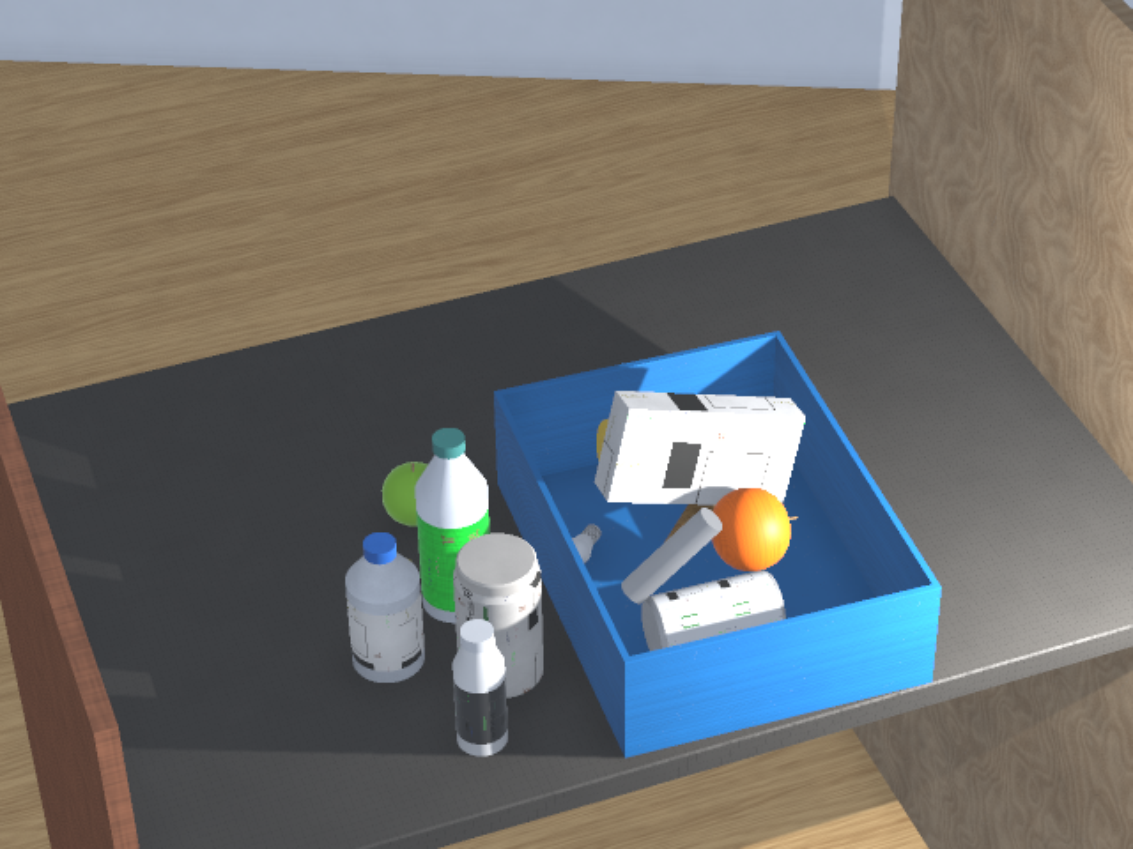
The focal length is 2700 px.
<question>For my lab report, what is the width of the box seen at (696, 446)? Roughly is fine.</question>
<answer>Around 10 cm, I'd say.</answer>
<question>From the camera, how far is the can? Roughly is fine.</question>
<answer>That's 249 cm.</answer>
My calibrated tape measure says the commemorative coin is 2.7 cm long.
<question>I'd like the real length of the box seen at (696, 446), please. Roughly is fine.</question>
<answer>About 19 cm, I think.</answer>
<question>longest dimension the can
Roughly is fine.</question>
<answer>Around 13 cm, longest side.</answer>
